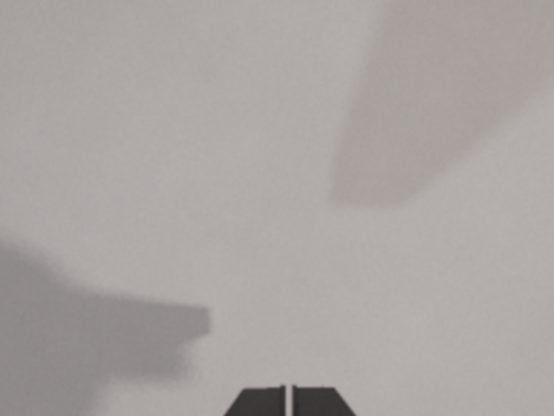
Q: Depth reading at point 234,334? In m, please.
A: roughly 0.158 m
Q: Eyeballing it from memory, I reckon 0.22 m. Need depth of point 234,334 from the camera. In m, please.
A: roughly 0.158 m
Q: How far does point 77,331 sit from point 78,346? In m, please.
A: roughly 0.004 m
